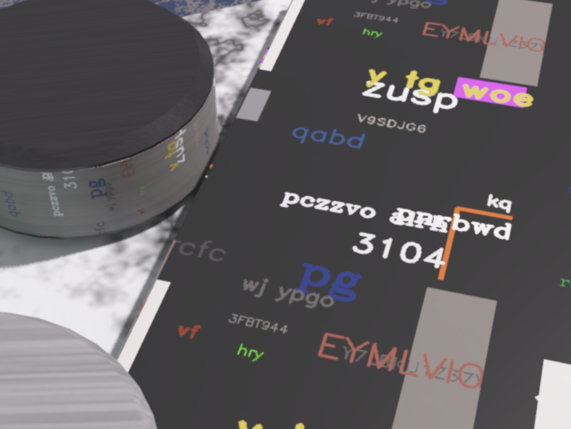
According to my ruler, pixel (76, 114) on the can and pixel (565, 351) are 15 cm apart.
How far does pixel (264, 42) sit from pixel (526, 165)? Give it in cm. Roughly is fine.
around 12 cm
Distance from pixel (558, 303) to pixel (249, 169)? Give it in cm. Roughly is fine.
around 10 cm
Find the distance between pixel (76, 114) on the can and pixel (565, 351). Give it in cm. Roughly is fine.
15 cm
